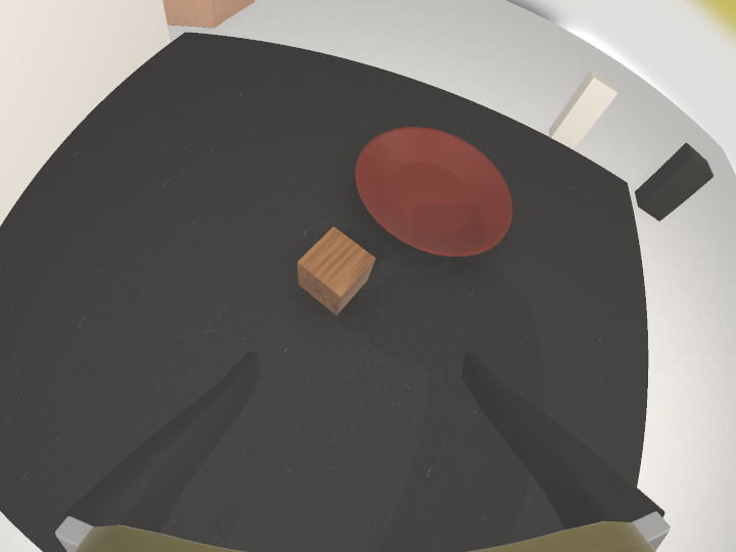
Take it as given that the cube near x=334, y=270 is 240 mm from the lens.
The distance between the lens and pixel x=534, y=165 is 388 mm.
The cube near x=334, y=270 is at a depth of 240 mm.
